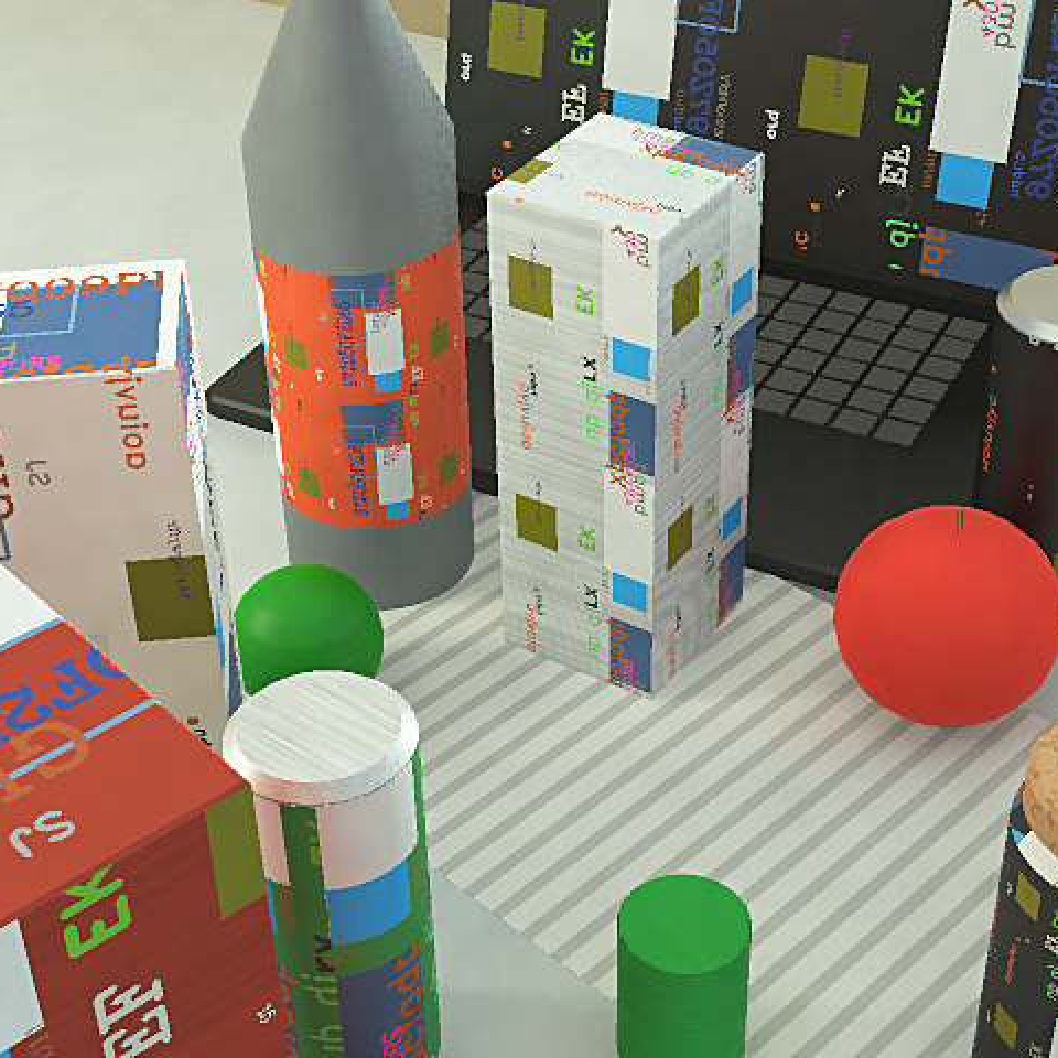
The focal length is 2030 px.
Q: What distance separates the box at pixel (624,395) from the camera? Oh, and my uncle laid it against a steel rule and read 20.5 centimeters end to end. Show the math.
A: Actual size = 20.5 cm, as given
Edges: (601, 679), (628, 120)
Size in pixels = sqrt((628 - 601)^2 + (679 - 120)^2) = 560 px
Depth = focal length * actual size / size in pixels = 2030 * 20.5 / 560 = 74.3 cm
